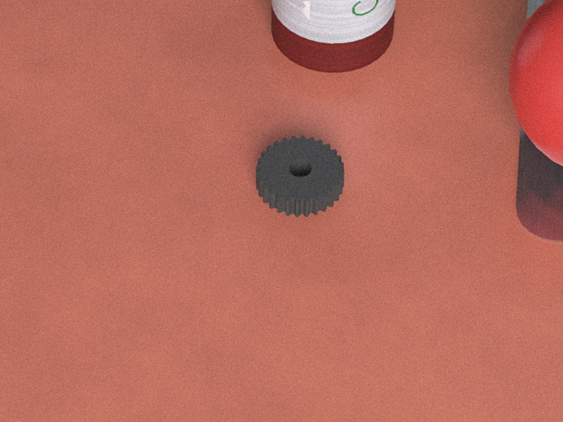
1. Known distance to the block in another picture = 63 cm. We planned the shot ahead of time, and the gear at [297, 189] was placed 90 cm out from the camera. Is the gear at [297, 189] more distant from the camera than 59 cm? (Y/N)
Y
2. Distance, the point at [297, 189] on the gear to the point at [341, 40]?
Around 6.9 cm
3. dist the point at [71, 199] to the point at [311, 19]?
Around 11.3 cm
